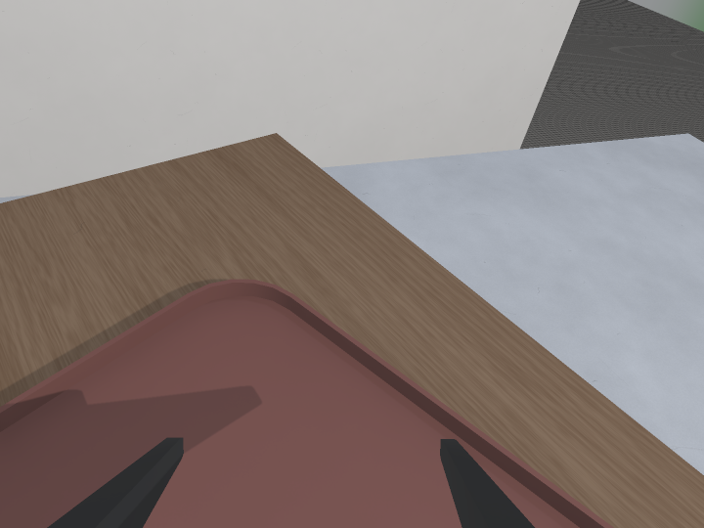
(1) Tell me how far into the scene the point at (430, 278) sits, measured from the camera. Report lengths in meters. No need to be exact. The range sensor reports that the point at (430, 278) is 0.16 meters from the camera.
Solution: 0.16 meters
